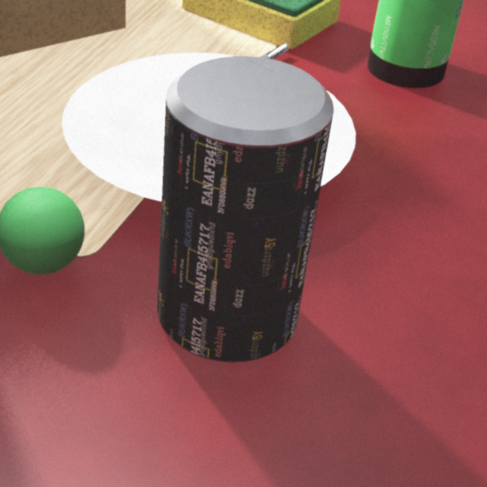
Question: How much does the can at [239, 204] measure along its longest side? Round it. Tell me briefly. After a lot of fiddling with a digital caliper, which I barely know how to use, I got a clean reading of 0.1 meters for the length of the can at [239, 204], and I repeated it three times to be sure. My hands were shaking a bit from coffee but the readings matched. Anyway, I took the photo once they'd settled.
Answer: It's 0.1 meters long.

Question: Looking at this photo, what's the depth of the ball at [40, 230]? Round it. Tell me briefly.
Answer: The camera is 0.32 meters from the ball at [40, 230].

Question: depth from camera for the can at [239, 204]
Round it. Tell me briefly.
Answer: The camera is 0.27 meters from the can at [239, 204].

